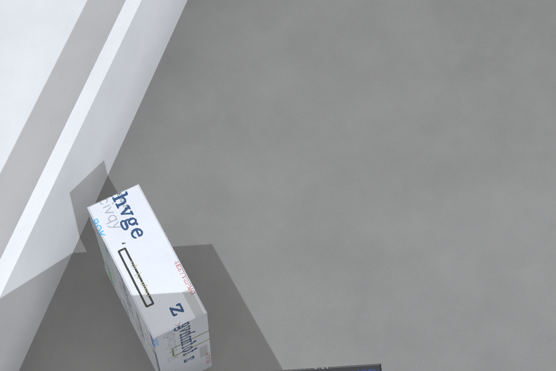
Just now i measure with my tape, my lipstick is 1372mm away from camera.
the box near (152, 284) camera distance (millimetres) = 493
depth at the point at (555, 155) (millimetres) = 622
